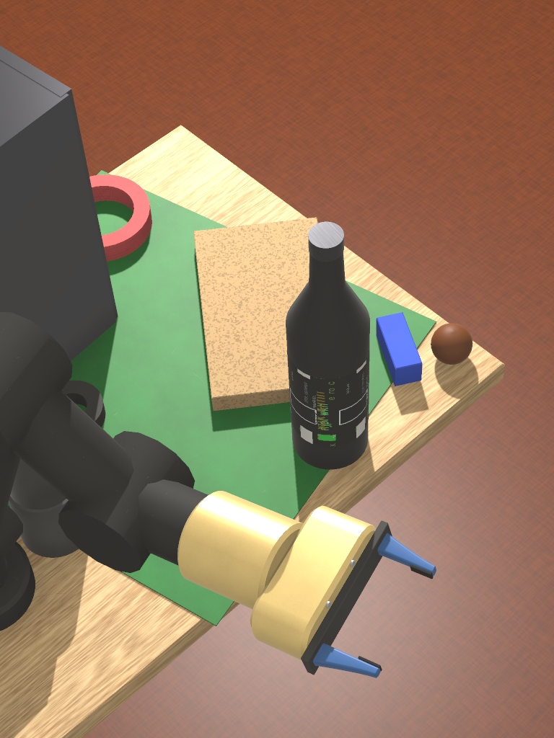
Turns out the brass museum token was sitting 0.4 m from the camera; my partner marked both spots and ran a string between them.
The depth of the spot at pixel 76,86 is 3.1 m.
